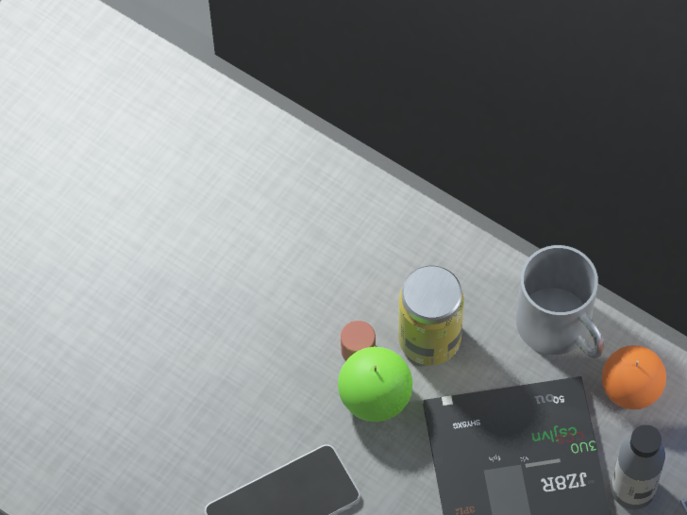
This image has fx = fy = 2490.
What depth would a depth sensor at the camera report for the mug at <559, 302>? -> Roughly 8.7 feet.
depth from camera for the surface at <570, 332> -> Somewhere near 8.5 feet.
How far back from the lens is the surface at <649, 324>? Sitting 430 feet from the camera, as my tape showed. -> That 430 feet doesn't fit this picture. I'd estimate 11 feet.
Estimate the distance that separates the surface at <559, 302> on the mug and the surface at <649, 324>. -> Straight line: 2.3 feet.
